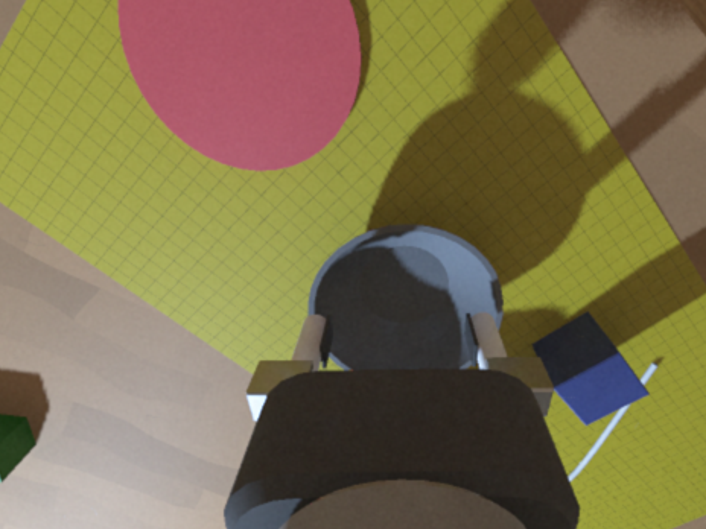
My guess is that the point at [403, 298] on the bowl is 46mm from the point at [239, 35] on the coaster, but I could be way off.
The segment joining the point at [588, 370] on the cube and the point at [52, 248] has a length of 305mm.
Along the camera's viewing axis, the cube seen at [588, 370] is 201mm out.
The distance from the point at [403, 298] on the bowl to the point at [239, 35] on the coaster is 152mm.
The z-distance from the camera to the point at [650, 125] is 179mm.
